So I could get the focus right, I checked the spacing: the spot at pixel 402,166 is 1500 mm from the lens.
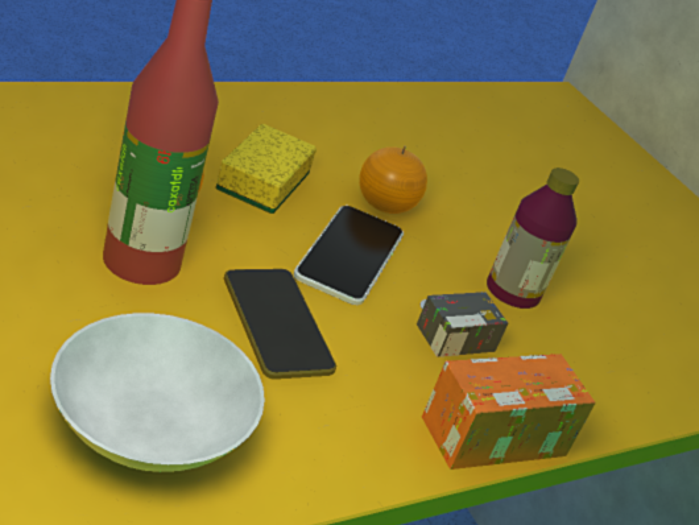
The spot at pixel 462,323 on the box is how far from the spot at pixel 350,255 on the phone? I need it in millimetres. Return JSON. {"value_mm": 200}
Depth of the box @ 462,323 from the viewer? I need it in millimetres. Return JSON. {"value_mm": 1307}
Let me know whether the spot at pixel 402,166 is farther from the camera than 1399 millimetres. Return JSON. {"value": true}
